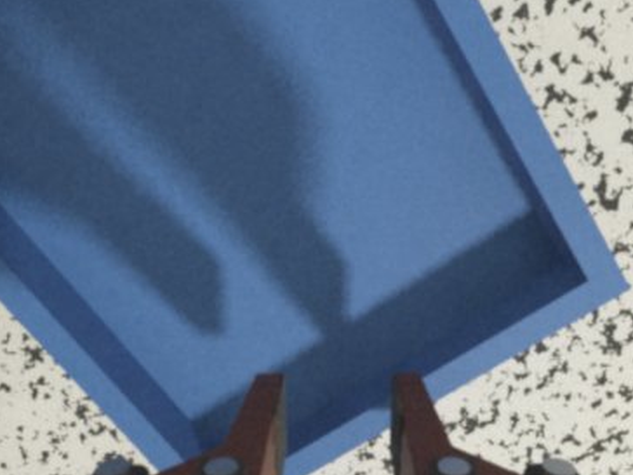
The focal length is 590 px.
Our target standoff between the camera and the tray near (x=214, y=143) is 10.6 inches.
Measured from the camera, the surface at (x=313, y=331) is 5.4 inches away.
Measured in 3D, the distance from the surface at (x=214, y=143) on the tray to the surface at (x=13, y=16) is 1.7 inches.
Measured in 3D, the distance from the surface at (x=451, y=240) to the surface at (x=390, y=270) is 0.6 inches.
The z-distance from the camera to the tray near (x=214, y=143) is 5 inches.
